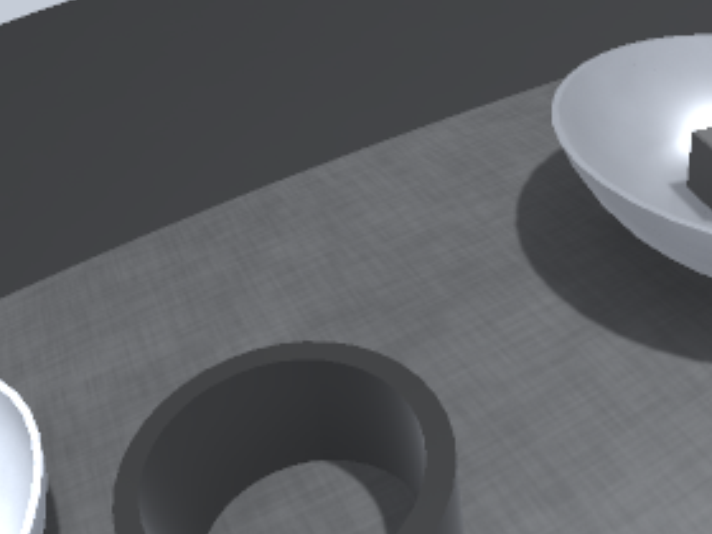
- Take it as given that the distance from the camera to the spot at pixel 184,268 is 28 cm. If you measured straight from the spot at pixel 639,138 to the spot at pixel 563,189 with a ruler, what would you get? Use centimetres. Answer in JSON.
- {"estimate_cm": 3.7}
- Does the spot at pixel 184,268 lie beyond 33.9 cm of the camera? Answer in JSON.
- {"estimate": false}
